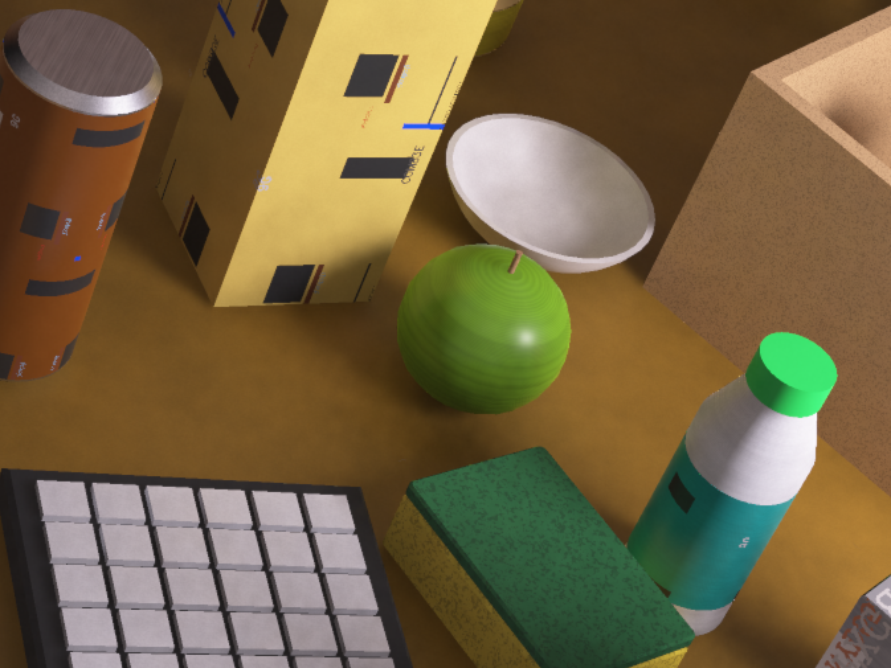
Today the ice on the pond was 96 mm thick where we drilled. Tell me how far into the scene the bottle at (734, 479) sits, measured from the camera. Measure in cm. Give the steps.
Real size: about 4.5 cm
Edge pixels: (679, 446), (787, 507)
Apparent size = sqrt((787 - 679)^2 + (507 - 446)^2) = 124 px
Focal length: about 2770 px
Depth = focal length * real size / apparent size = 2770 * 4.5 / 124 = 100.5 cm
